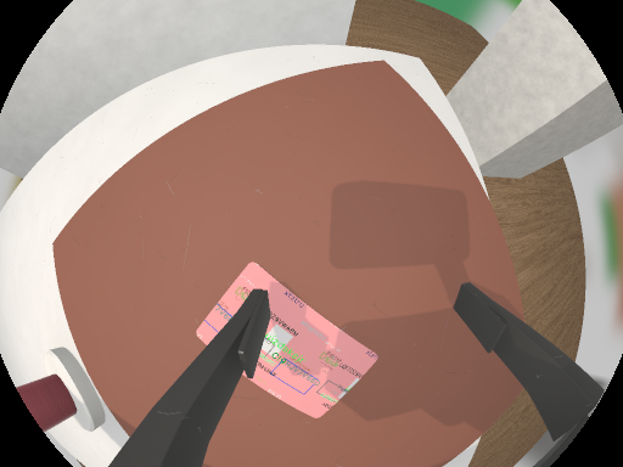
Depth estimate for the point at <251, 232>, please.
102mm.
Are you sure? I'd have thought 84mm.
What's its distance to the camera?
102mm.
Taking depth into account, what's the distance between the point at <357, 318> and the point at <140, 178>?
160mm.
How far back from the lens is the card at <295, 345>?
94mm.
